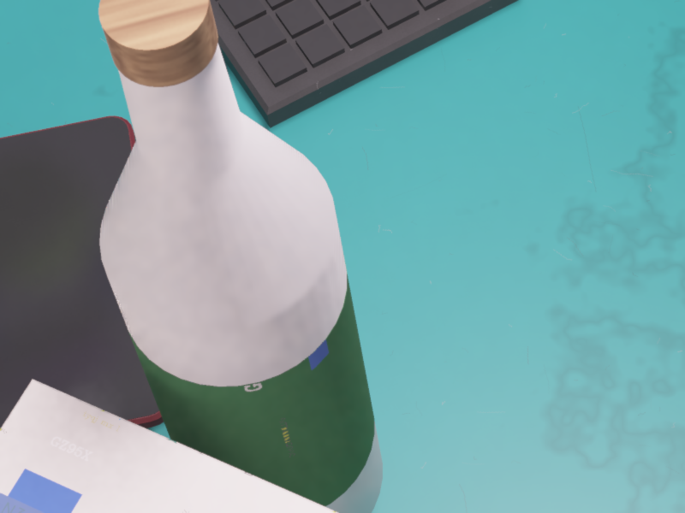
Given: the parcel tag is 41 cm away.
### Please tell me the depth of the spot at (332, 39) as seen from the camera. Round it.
Somewhere near 89 cm.

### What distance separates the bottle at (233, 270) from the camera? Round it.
Depth: 61 cm.

